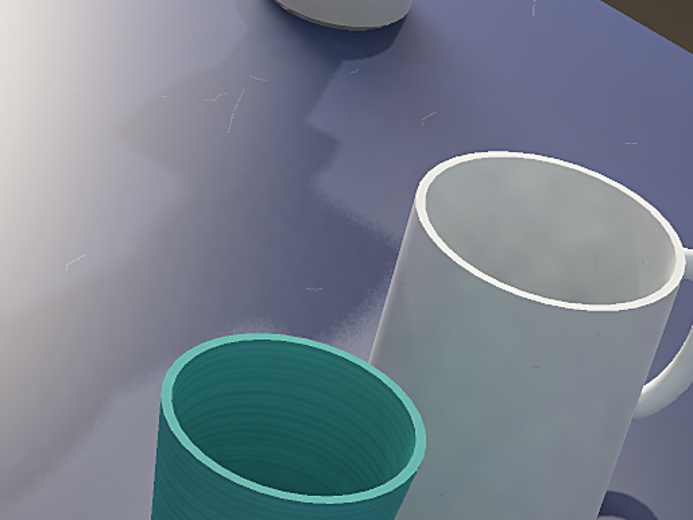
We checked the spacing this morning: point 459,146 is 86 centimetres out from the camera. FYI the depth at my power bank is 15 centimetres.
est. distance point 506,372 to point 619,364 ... 3 centimetres
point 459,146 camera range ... 86 centimetres
